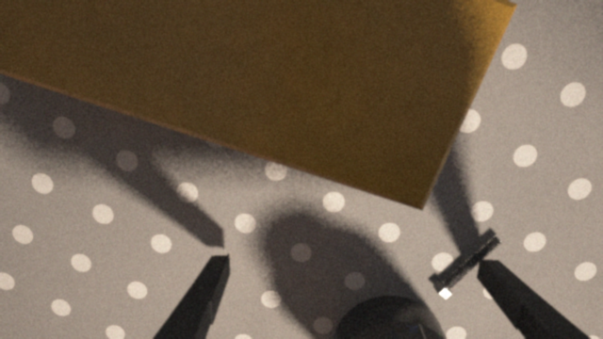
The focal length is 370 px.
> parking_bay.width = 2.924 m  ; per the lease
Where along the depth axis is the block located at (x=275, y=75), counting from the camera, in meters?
0.091 m
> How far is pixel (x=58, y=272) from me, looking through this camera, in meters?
0.147 m
